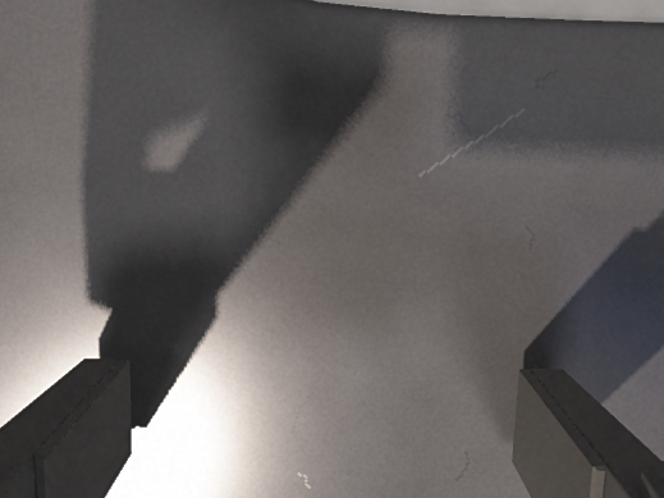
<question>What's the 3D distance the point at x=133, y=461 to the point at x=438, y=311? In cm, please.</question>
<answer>7</answer>
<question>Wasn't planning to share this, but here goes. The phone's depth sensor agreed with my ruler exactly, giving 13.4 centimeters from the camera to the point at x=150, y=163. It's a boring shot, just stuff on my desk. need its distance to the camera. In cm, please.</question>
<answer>13.4</answer>
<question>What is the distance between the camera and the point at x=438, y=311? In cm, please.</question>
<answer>13.9</answer>
